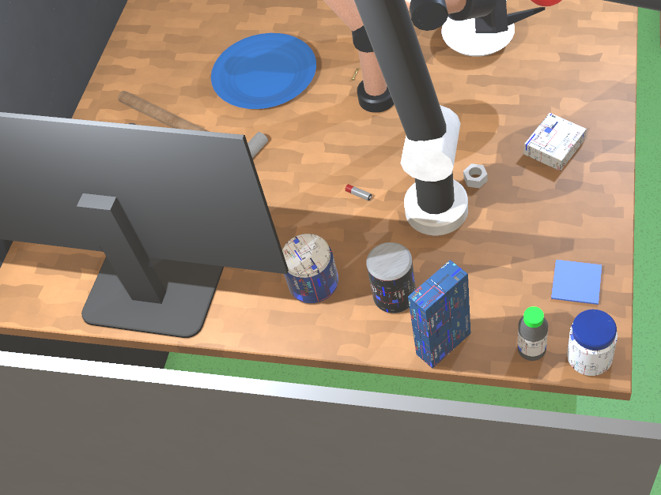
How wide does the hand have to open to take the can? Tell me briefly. It's about 7 centimeters across.
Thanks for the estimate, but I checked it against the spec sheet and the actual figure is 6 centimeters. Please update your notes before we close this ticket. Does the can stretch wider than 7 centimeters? no
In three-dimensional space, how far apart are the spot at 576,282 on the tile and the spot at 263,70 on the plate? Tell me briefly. I get 67 centimeters.
